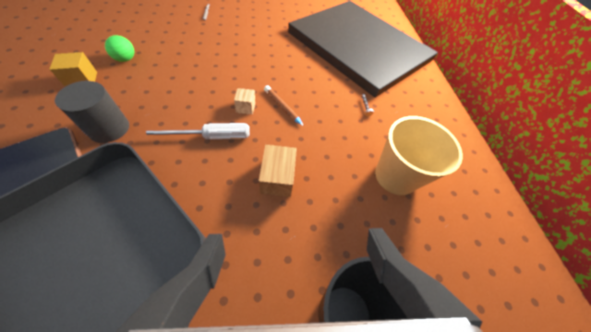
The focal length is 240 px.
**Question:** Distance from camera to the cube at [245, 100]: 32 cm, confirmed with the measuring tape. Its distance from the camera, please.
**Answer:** 32 cm

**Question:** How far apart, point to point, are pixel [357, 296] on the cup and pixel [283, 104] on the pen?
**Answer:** about 25.3 cm

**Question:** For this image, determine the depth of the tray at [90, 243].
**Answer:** about 23 cm

